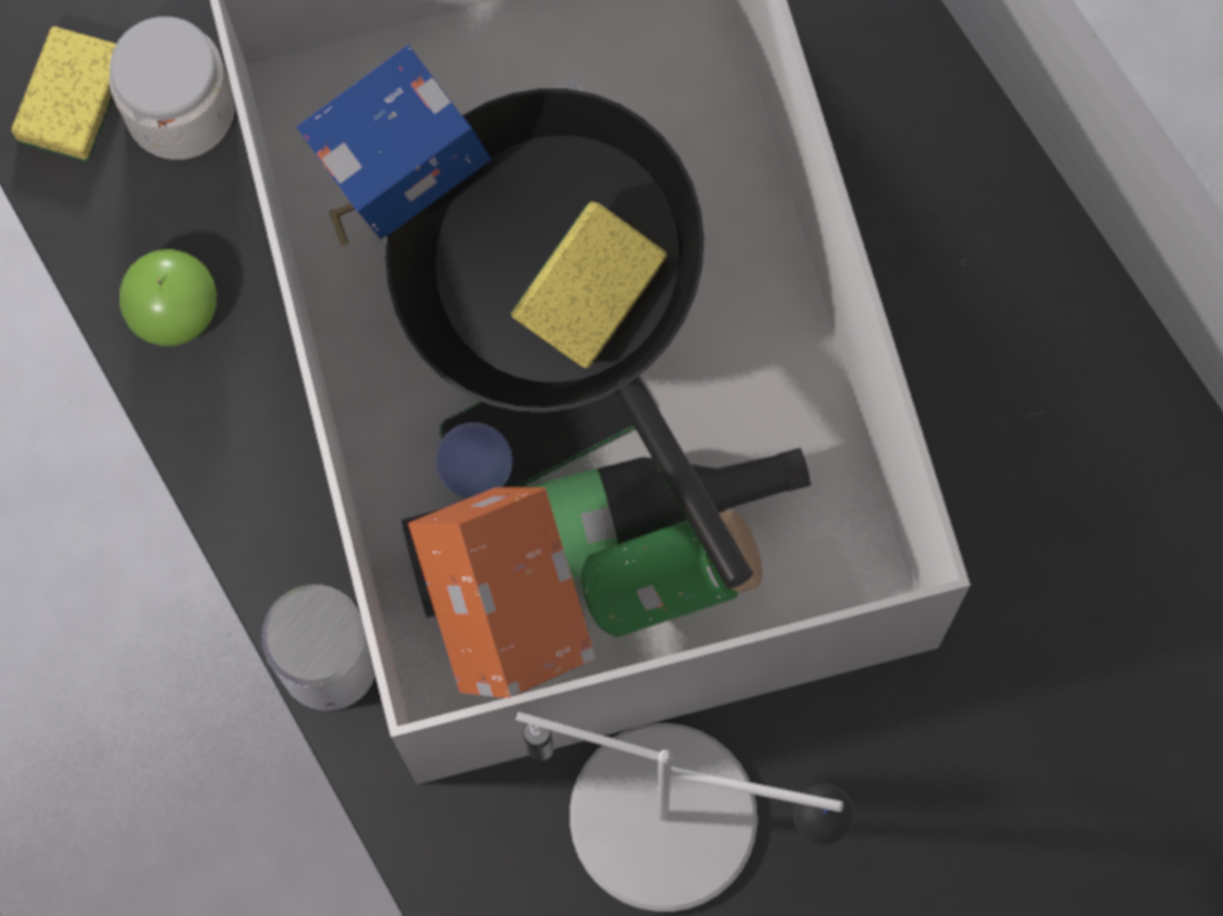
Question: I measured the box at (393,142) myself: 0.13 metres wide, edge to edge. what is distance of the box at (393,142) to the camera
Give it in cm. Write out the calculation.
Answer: True size = 13.0 cm (as stated)
Edge pixels: (338, 183), (450, 101)
Size in the image = sqrt((450 - 338)**2 + (183 - 101)**2) = 139 px
Focal length ~ 2840 px
Depth = focal length * true size / size in the image = 2840 * 13.0 / 139 = 265.6 cm
